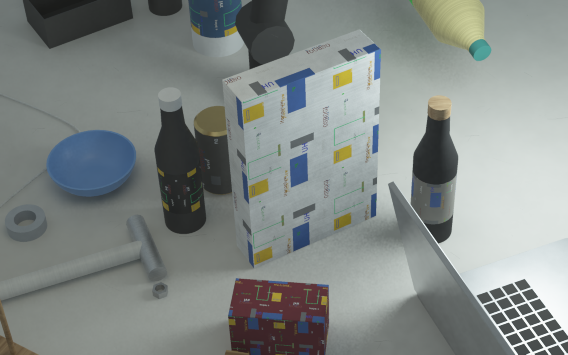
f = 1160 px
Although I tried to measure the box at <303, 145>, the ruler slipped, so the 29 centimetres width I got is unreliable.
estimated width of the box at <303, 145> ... 21 centimetres.
